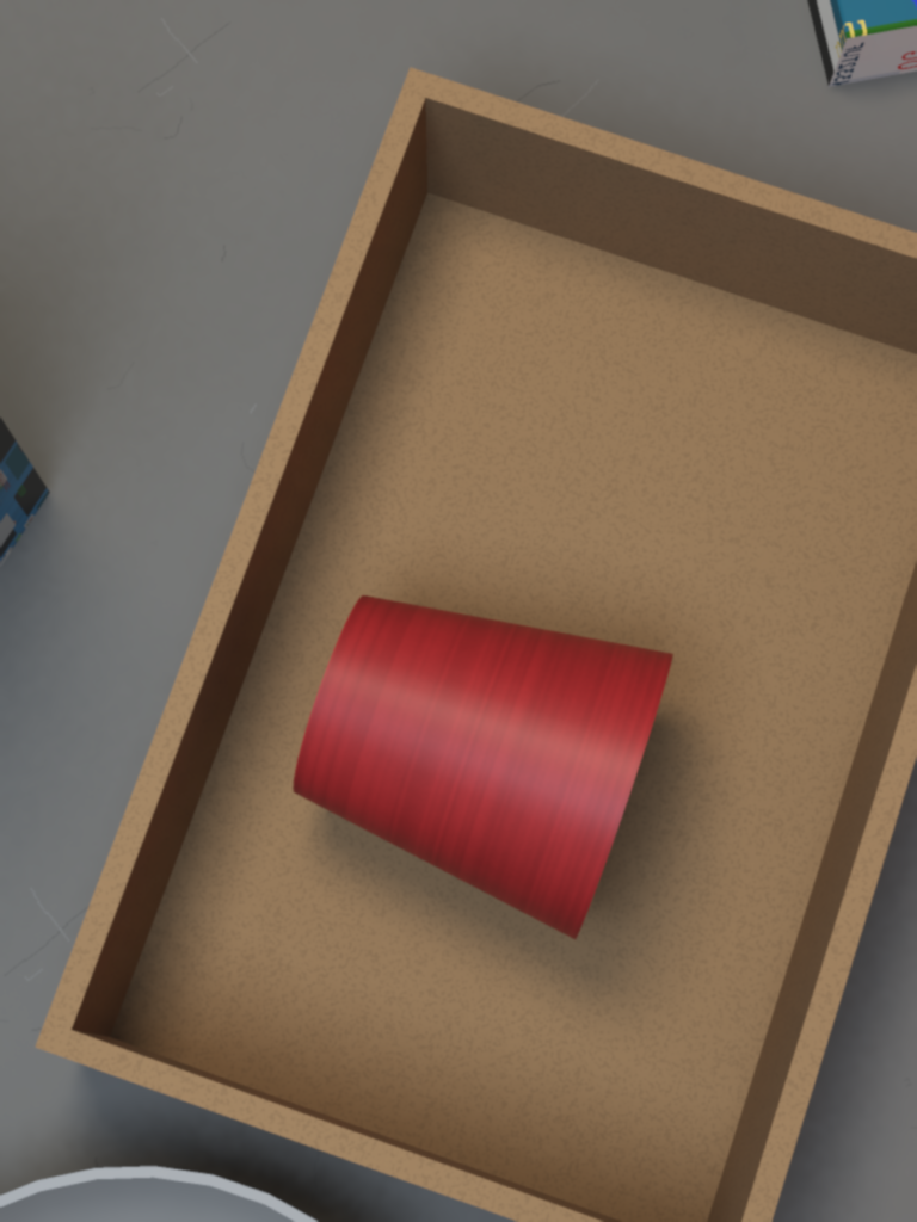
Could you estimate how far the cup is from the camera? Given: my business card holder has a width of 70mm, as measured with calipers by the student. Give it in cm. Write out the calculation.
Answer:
Actual size ~ 9.0 cm
Edges: (318, 694), (627, 797)
Apparent size = sqrt((627 - 318)**2 + (797 - 694)**2) = 326 px
Focal length ~ 2280 px
Distance from the camera = focal length * actual size / apparent size = 2280 * 9.0 / 326 = 62.9 cm
